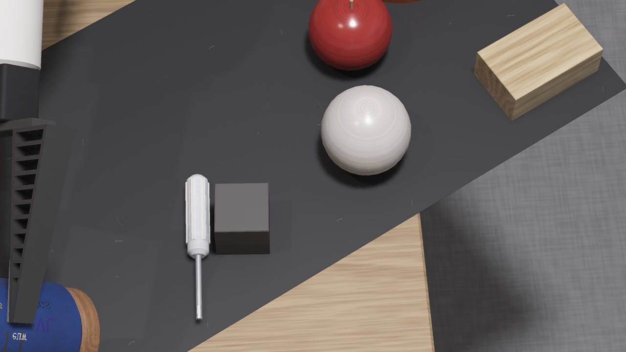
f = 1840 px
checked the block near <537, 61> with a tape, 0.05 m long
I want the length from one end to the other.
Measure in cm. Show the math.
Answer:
Physical span = 5.0 cm (from the question)
So the length is 5.0 cm.
